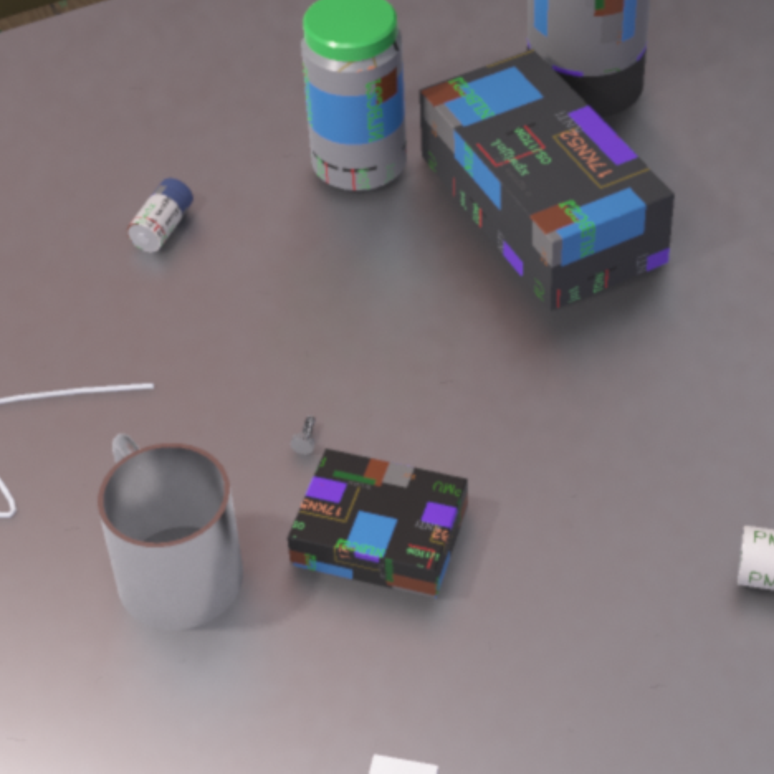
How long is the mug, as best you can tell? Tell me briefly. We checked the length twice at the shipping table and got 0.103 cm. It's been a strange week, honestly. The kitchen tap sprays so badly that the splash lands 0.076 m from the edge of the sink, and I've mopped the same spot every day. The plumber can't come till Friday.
That 0.103 cm doesn't fit this picture. I'd estimate 0.103 m.
